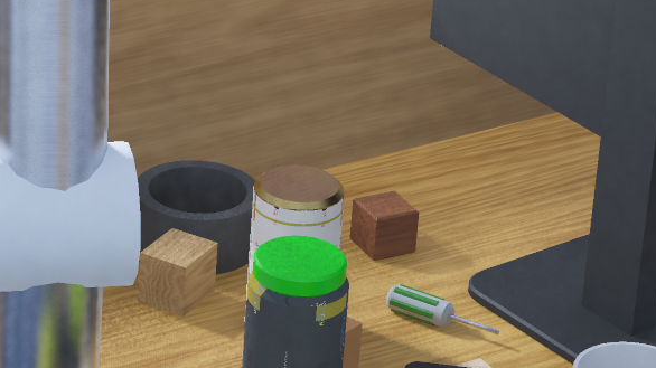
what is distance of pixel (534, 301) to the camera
around 2.8 m
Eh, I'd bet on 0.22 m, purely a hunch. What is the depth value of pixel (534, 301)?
around 2.8 m
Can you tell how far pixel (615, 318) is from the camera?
around 2.77 m
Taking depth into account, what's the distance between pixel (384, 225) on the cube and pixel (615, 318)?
around 0.2 m
